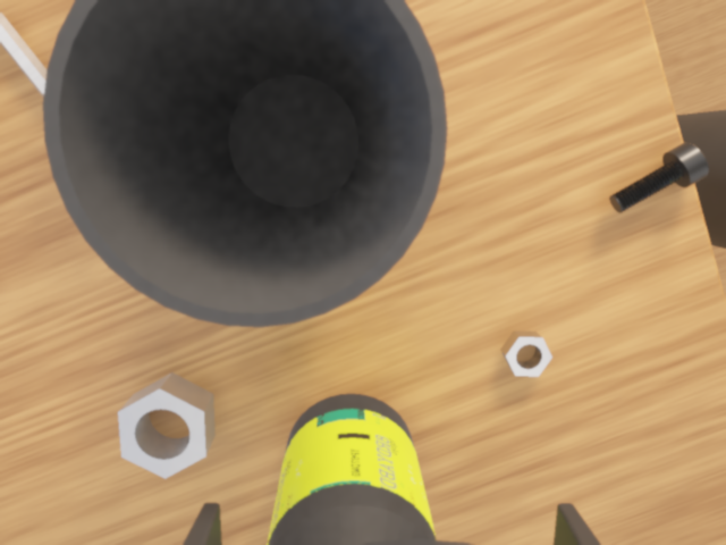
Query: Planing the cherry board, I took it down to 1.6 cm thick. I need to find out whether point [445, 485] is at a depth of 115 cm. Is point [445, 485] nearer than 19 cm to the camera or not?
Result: no
